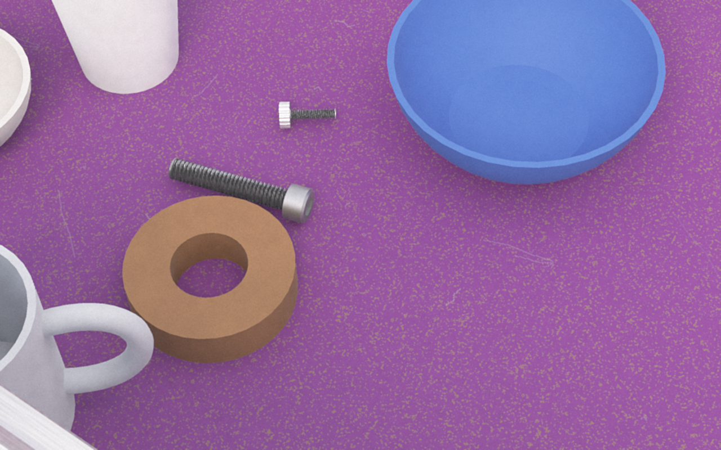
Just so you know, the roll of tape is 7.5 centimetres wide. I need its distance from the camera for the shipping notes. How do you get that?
Actual span ~ 7.5 cm (as stated)
Edges: (127, 296), (295, 262)
Span in pixels = sqrt((295 - 127)**2 + (296 - 262)**2) = 171 px
Focal length ~ 1400 px
Depth = focal length * actual span / span in pixels = 1400 * 7.5 / 171 = 61.4 cm
